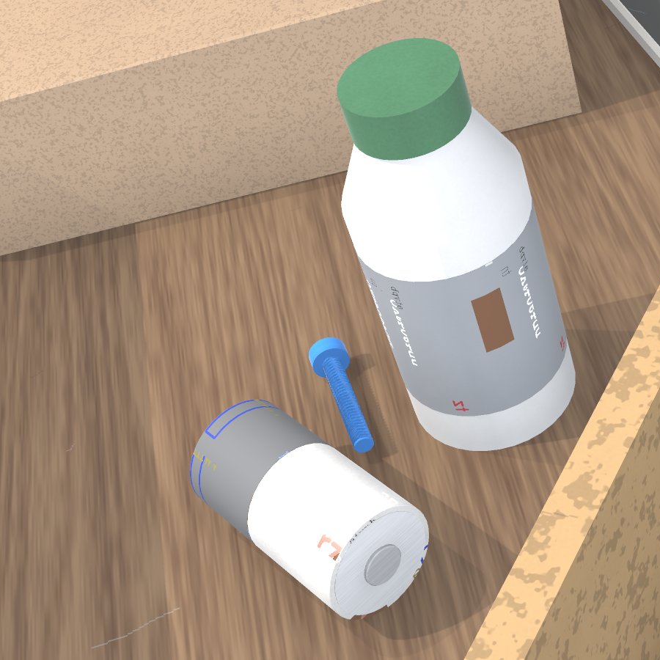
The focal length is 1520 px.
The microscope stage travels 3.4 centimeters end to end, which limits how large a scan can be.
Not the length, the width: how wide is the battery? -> ~3.2 centimeters
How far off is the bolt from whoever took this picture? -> ~44.6 centimeters
